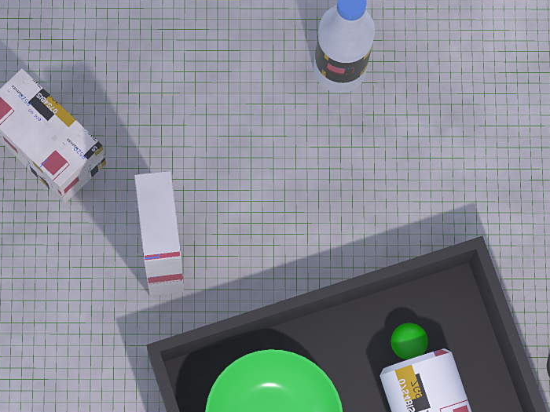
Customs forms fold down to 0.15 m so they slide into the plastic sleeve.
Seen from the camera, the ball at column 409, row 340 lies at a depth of 2.34 m.
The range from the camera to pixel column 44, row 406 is 2.38 m.
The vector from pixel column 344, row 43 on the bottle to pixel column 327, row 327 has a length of 0.32 m.
